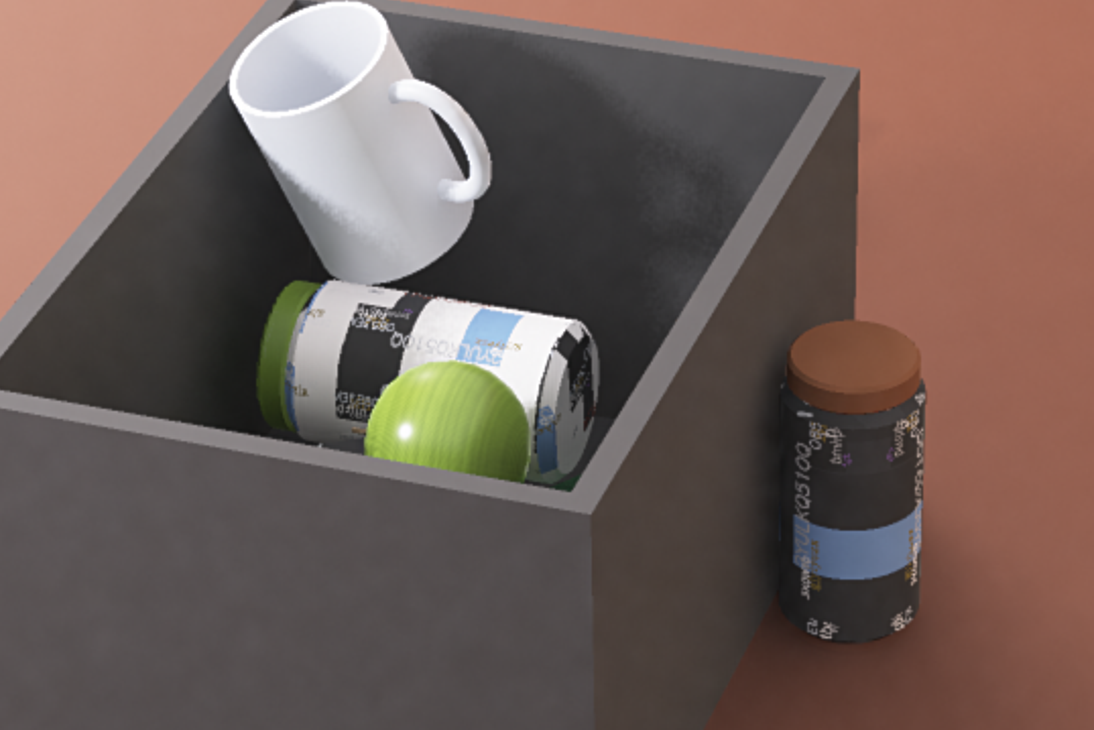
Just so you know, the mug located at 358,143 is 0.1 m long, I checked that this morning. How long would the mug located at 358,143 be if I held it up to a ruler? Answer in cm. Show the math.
Real size = 10.0 cm (given)
No estimate is needed, so the answer is 10.0 cm.
